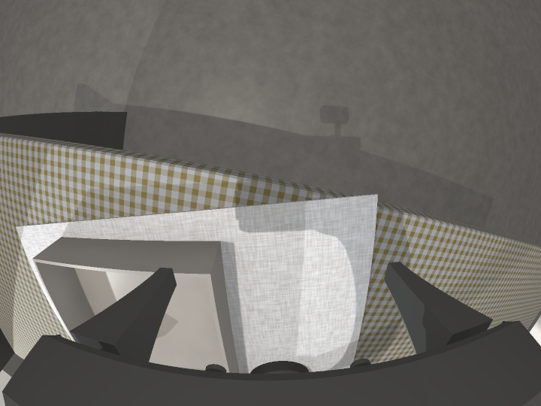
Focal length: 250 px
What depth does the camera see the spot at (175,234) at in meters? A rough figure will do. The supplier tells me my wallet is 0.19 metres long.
~0.23 metres

